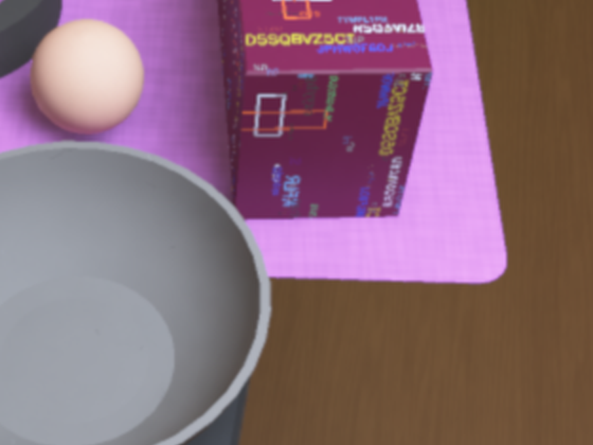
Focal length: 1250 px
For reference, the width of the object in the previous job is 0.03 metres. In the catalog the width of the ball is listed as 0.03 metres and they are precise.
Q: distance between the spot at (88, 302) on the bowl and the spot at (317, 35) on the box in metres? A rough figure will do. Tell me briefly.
Straight line: 0.09 metres.
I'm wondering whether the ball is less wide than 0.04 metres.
yes
